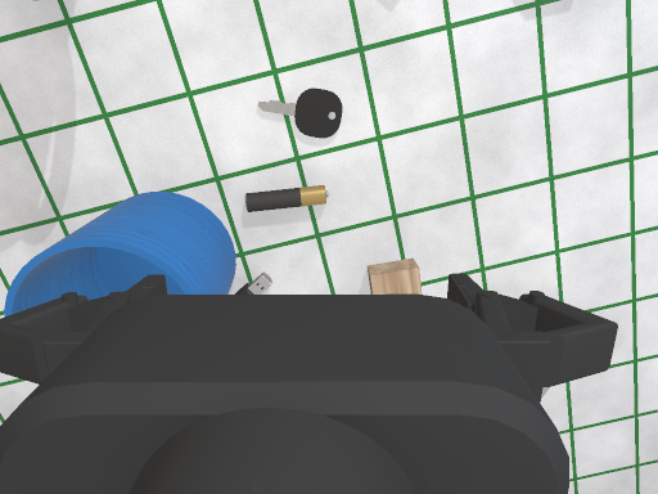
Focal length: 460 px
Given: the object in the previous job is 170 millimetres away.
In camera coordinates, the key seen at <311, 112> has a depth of 243 millimetres.
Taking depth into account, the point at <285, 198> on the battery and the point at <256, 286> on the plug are 55 millimetres apart.
